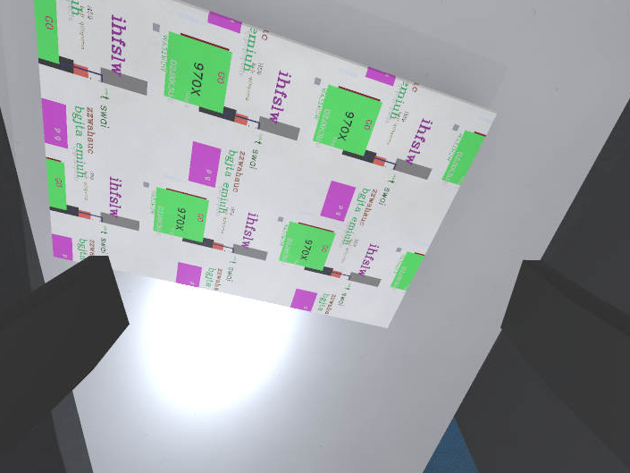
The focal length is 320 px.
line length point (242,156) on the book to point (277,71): 4.2 centimeters.
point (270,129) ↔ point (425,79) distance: 8.4 centimeters.
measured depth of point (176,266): 18.3 centimeters.
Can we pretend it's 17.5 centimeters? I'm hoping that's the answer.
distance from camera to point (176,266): 18.3 centimeters.
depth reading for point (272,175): 16.1 centimeters.
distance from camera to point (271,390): 26.1 centimeters.
